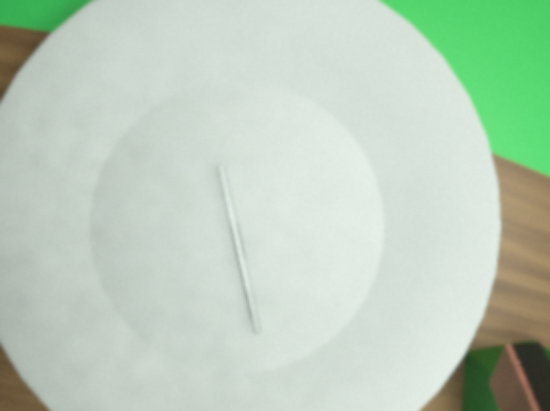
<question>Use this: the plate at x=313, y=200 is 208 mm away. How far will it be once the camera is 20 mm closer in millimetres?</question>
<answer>188 mm.</answer>
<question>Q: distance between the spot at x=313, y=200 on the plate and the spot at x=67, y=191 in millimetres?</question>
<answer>99 mm.</answer>
